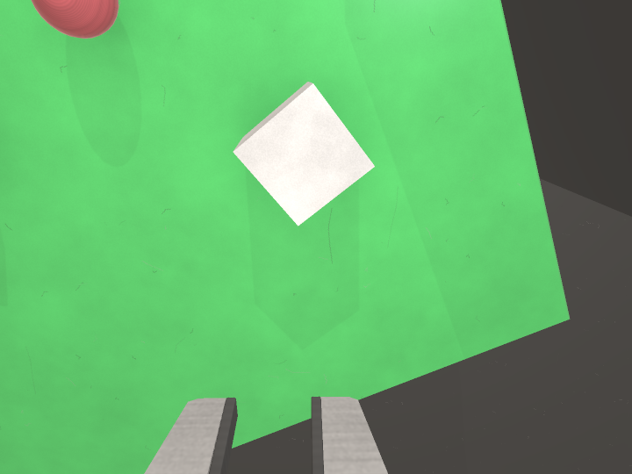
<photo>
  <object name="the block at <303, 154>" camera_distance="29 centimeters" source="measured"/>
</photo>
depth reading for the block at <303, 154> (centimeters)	29
